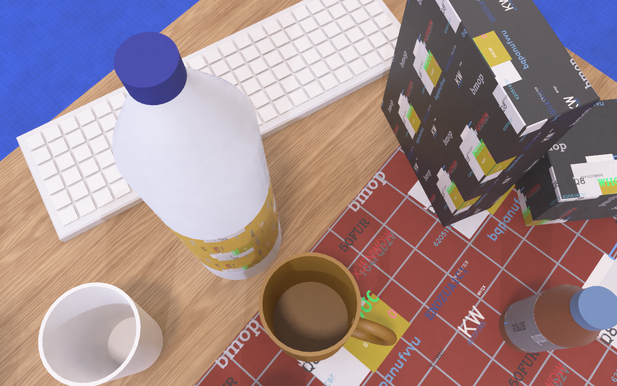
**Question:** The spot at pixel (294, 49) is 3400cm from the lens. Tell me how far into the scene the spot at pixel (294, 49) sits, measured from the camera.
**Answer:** I think there's been a mix-up: it looks like 58.8cm, not 3400cm.

